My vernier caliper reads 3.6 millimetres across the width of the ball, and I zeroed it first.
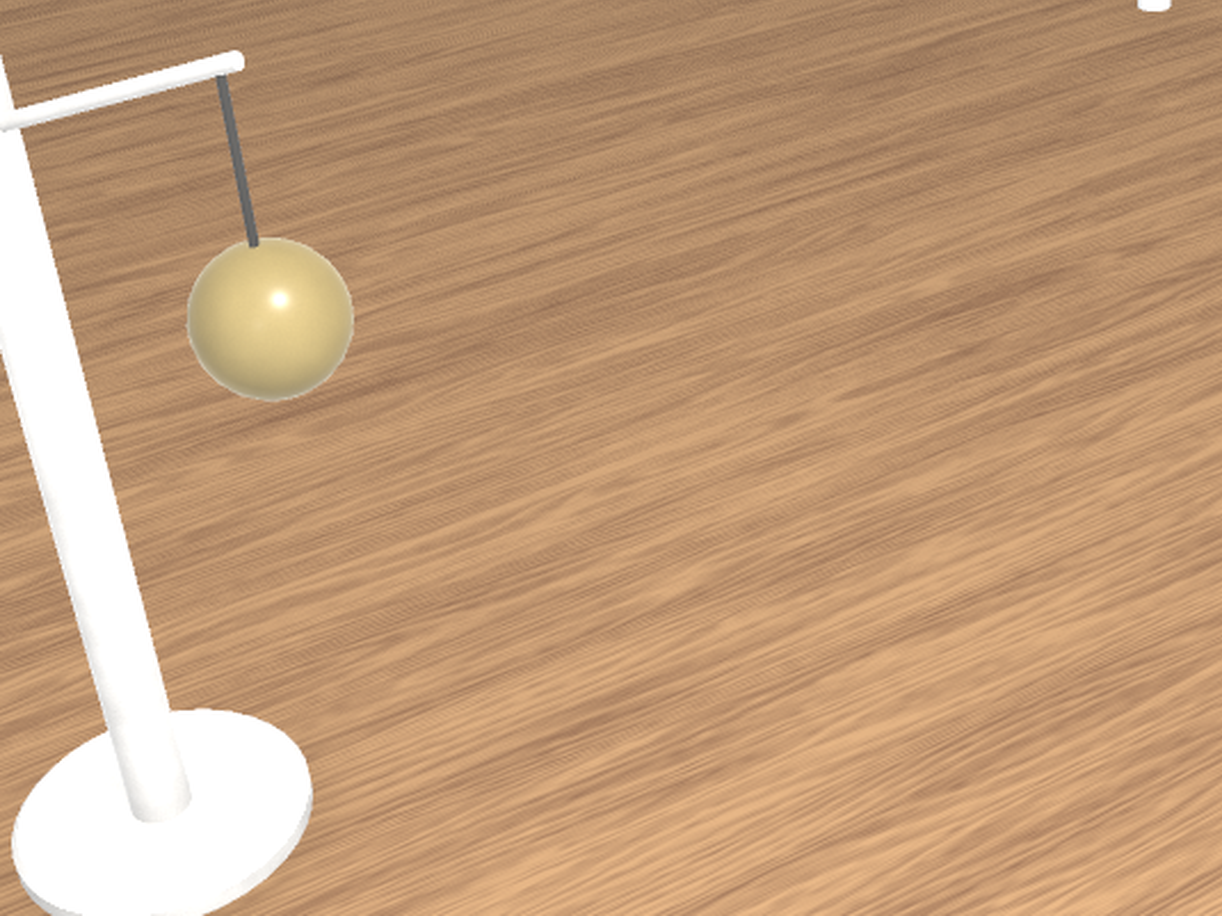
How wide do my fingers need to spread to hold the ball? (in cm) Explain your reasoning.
3.6 millimetres can't be right, so I'll go by the picture.
Depth ≈ 66.3 cm
Opposite edges: (188, 318), (352, 318)
Size in the image = 352 - 188 = 164 px
Focal length ≈ 1940 px
Actual size = depth * size in the image / focal length = 66.3 * 164 / 1940 = 5.6 cm
